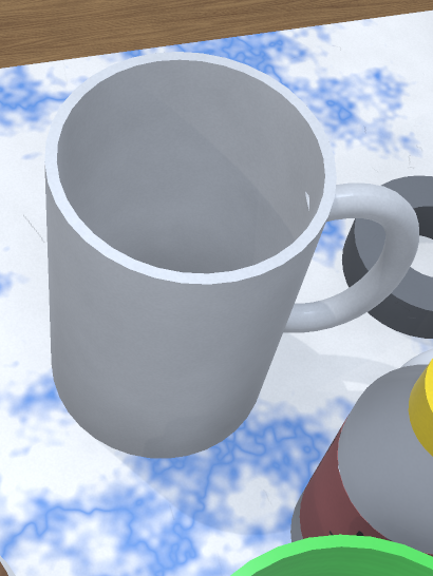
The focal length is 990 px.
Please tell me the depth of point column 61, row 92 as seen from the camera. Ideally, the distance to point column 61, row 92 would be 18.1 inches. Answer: about 16 inches
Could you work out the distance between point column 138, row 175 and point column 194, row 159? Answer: about 0.7 inches
